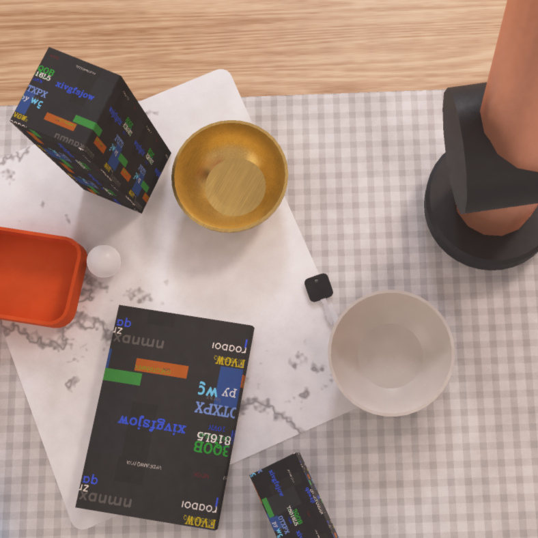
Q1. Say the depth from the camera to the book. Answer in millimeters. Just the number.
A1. 858

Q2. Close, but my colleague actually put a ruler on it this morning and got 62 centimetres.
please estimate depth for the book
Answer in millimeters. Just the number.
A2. 620

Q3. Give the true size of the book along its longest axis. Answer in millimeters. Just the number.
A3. 145

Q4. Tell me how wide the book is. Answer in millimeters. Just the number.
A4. 101

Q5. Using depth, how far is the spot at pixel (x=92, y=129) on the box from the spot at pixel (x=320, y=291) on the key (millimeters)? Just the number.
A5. 206

